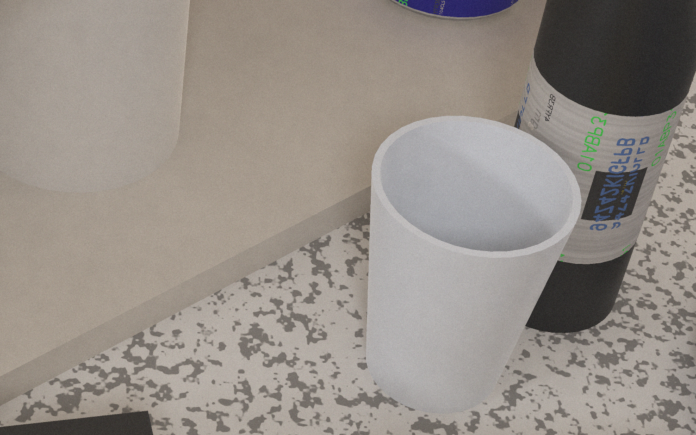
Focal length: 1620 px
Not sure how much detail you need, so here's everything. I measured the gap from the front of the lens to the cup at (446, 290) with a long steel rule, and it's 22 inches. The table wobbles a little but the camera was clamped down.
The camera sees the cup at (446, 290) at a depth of 22 inches.
